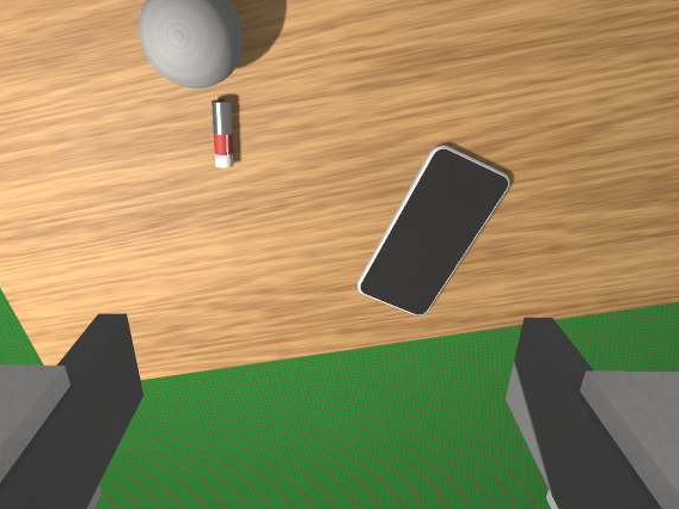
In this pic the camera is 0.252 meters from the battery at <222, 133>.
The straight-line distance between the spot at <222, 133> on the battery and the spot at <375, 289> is 0.136 meters.
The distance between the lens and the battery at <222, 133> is 0.252 meters.
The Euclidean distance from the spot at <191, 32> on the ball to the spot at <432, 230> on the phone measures 0.17 meters.
